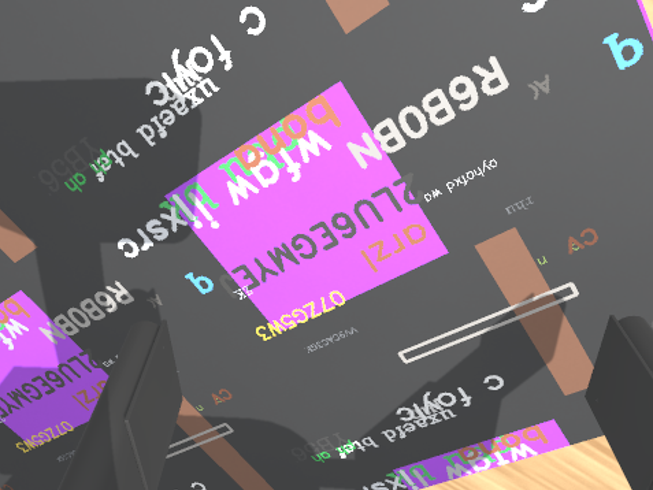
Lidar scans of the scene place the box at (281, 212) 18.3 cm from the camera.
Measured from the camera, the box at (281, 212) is 18.3 cm away.
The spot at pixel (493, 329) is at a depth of 19.4 cm.
